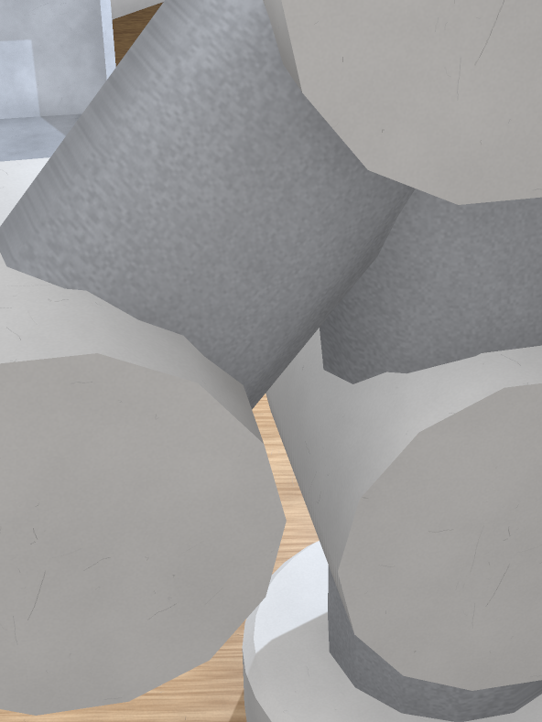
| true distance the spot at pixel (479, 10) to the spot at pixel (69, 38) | 1.492 meters |
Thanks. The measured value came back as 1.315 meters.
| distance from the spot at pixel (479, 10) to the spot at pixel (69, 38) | 1.315 meters |
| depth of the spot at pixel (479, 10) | 0.239 meters |
